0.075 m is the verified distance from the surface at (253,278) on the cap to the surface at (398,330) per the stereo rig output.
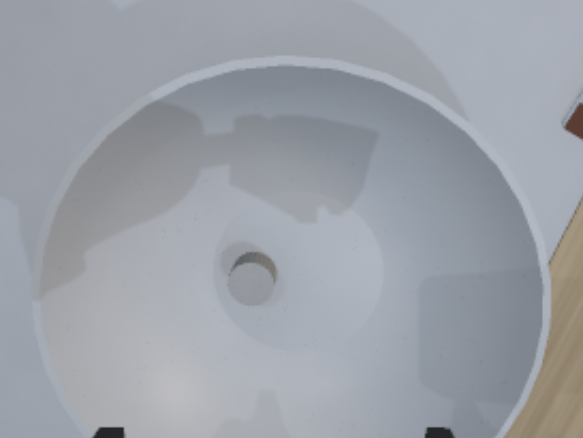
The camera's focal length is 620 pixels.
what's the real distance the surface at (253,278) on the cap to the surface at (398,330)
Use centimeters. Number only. 7.5
